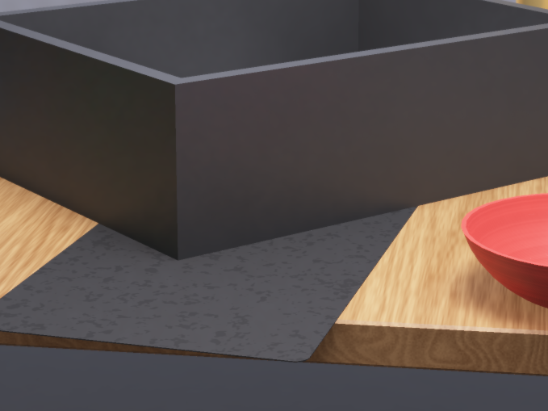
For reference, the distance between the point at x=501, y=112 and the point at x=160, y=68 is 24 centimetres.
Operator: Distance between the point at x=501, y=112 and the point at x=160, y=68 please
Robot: 24 centimetres
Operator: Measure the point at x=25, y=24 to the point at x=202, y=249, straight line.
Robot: 23.6 centimetres
